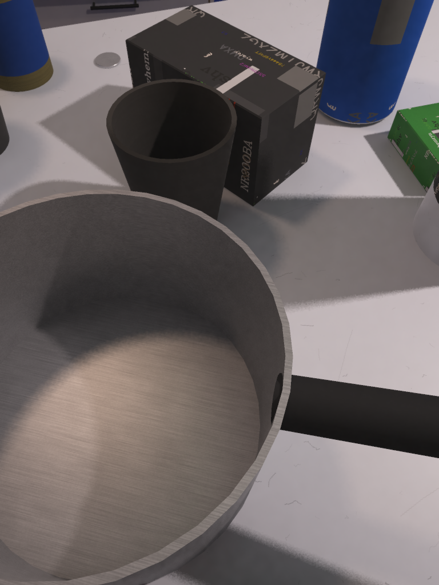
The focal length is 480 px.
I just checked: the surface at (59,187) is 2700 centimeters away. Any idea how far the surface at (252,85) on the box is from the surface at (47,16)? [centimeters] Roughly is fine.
159 centimeters

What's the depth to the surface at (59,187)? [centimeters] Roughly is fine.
2700 centimeters can't be right. It looks like about 37 centimeters.

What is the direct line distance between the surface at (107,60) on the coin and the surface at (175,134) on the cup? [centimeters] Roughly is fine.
19 centimeters

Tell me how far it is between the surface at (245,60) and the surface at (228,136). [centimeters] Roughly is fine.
9 centimeters

